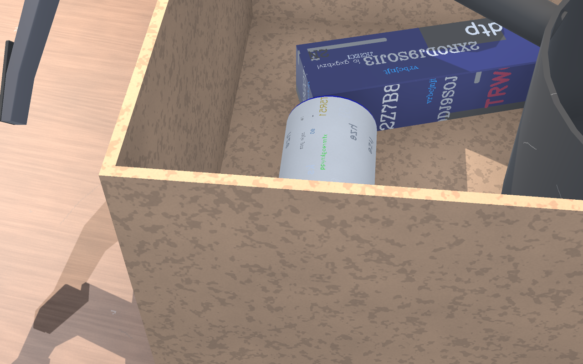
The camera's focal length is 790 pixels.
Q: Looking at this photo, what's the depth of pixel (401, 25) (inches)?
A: 22.2 inches.
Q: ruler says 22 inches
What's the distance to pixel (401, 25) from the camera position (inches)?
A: 22 inches.
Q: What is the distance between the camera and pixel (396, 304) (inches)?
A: 11.6 inches.
